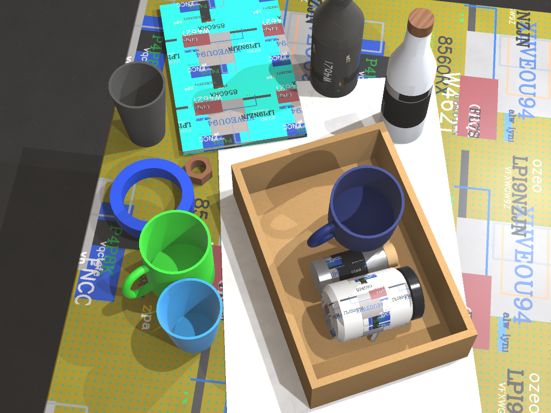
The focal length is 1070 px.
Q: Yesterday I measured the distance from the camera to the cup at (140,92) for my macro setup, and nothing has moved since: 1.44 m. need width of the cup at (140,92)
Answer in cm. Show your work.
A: Depth ≈ 144.0 cm, as given
Endpoints: (115, 104), (165, 104)
Span in the image = 165 - 115 = 50 px
Physical span = depth · span in the image / focal length = 144.0 · 50 / 1070 = 6.7 cm
